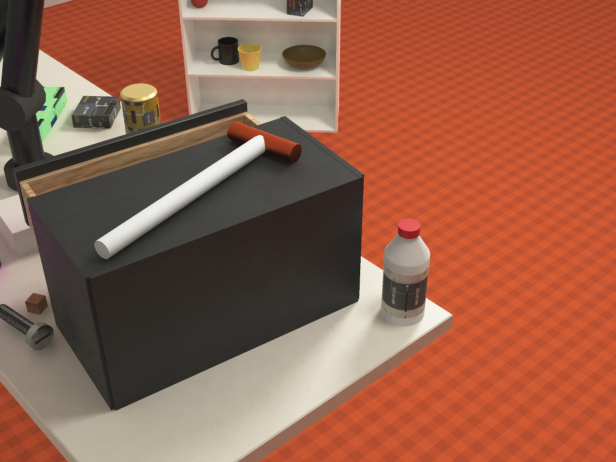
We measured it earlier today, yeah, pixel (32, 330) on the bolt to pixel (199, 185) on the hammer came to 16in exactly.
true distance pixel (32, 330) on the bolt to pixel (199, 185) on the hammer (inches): 16
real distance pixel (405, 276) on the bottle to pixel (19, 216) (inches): 31.6
